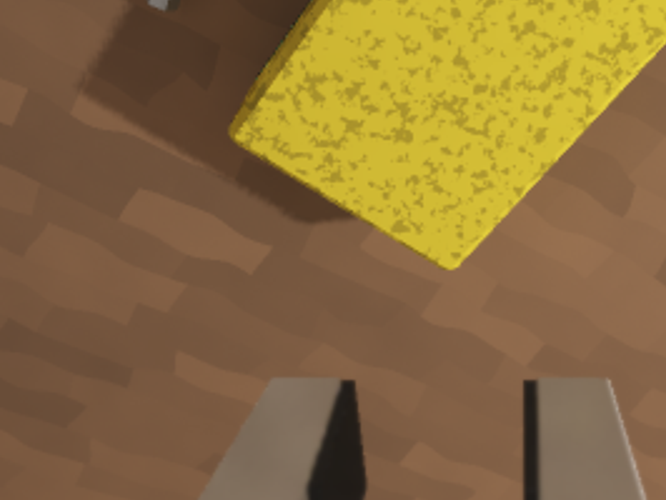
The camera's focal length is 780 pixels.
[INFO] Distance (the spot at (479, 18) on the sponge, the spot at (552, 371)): 0.134 m
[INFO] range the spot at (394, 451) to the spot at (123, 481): 0.093 m
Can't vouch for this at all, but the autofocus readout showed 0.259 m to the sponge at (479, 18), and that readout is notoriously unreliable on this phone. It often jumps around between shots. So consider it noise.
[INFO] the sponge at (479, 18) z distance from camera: 0.156 m
